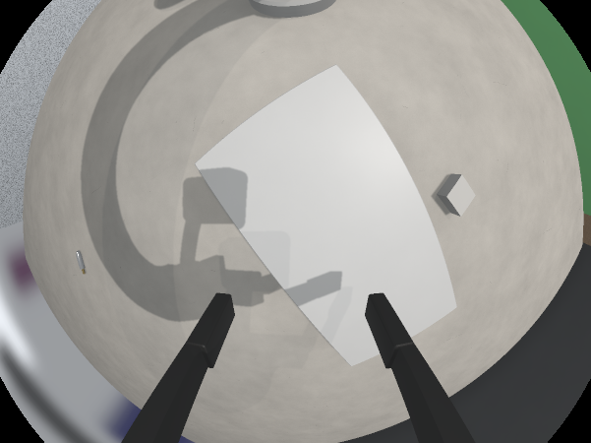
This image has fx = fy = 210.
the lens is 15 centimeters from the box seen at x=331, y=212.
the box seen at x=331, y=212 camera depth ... 15 centimeters.
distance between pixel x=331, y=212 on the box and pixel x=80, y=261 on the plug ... 46 centimeters.
